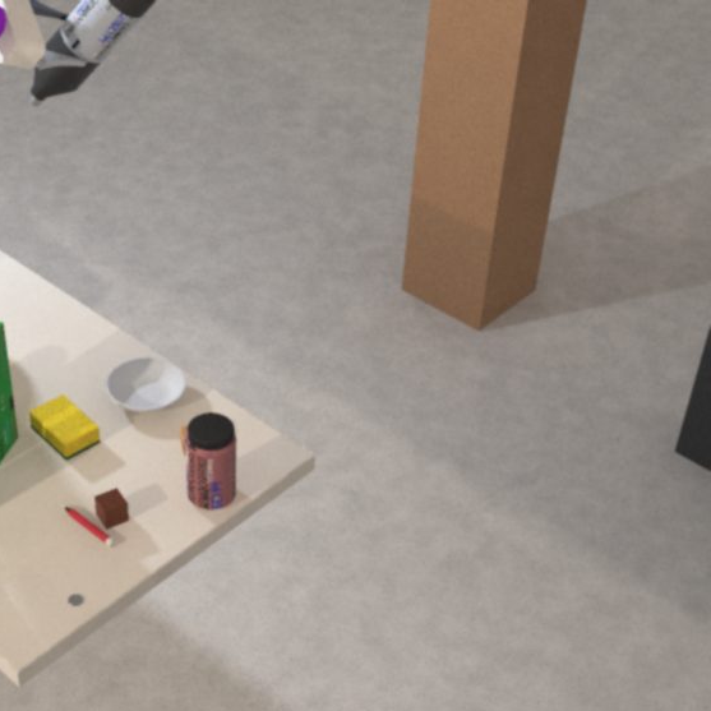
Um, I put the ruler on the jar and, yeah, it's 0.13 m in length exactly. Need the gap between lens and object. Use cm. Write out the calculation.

True size = 13.0 cm (given)
Edges: (210, 412), (210, 508)
Apparent size = 508 - 412 = 96 px
Focal length: about 1420 px
Depth = focal length * true size / apparent size = 1420 * 13.0 / 96 = 192.3 cm
